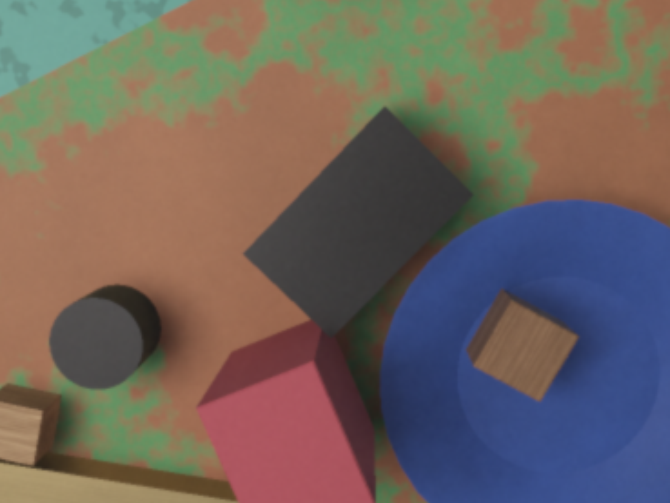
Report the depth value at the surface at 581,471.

About 17.3 inches.

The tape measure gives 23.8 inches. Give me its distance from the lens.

It's 23.8 inches, as stated.

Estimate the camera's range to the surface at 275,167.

That's 23.4 inches.

